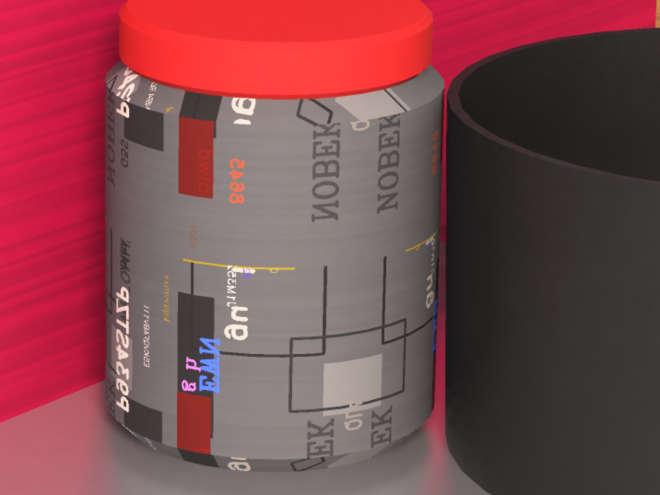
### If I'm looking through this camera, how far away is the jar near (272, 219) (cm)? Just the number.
77.5

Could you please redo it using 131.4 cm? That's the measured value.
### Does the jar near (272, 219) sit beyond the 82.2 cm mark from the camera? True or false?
True.

